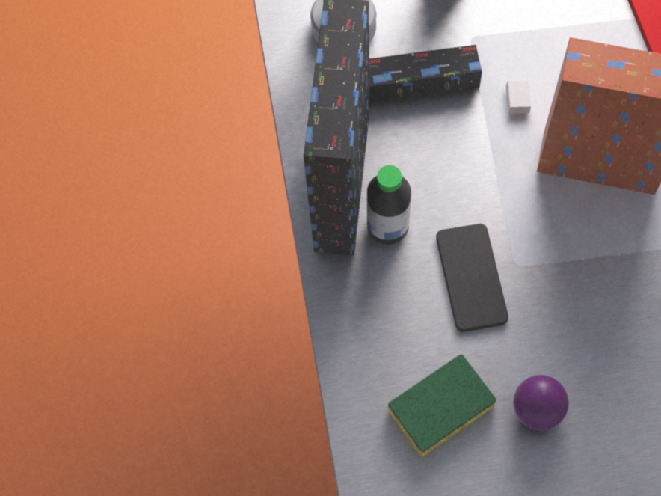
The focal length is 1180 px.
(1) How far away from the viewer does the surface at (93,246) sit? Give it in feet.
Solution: 7.4
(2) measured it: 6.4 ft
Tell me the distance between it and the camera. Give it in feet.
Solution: 6.4
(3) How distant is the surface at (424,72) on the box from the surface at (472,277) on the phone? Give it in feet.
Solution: 0.8
